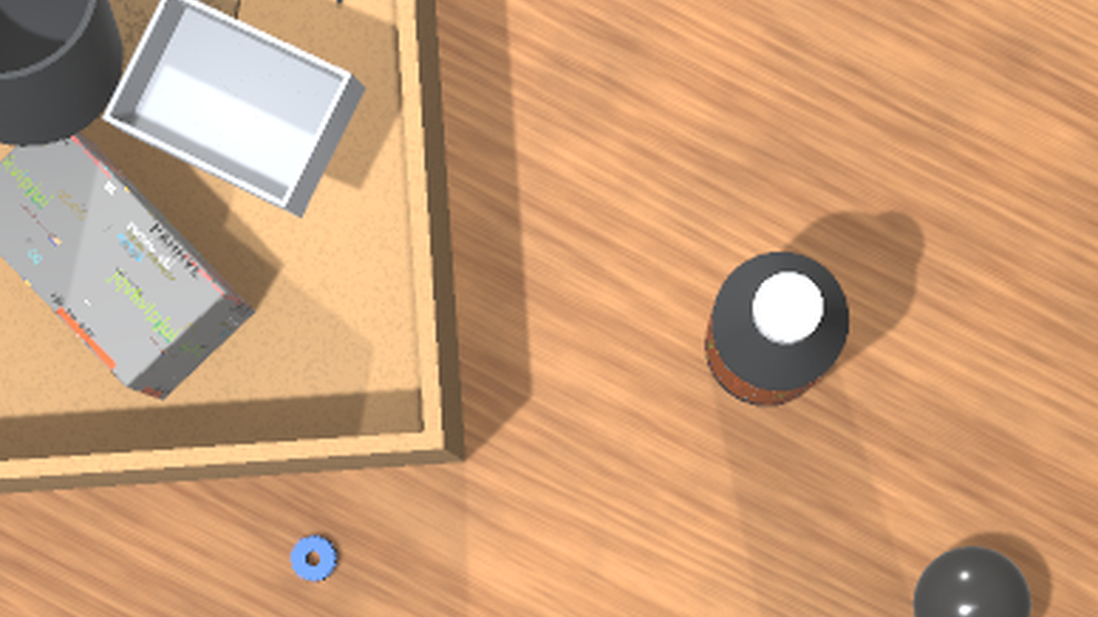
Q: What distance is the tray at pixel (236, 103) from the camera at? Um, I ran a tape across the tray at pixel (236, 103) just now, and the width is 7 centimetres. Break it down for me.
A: Real span = 7.0 cm (as stated)
Opposite edges: (201, 169), (268, 35)
Span in pixels = √((268 − 201)² + (169 − 35)²) = 150 px
Focal length ≈ 2040 px
Depth = focal length × real span / span in pixels = 2040 × 7.0 / 150 = 95.2 cm
